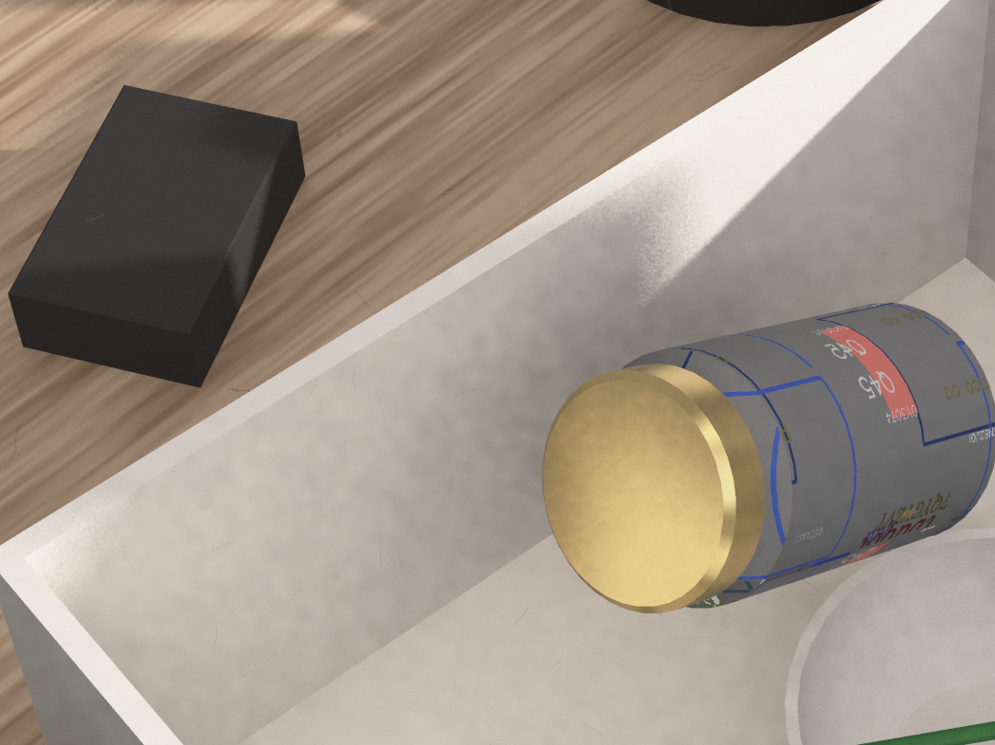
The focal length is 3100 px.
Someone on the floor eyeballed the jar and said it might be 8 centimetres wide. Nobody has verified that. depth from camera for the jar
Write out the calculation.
Physical size ≈ 5.9 cm
Edges: (739, 332), (801, 579)
Apparent size = √((801 − 739)² + (579 − 332)²) = 255 px
Distance = focal length × physical size / apparent size = 3100 × 5.9 / 255 = 71.7 cm
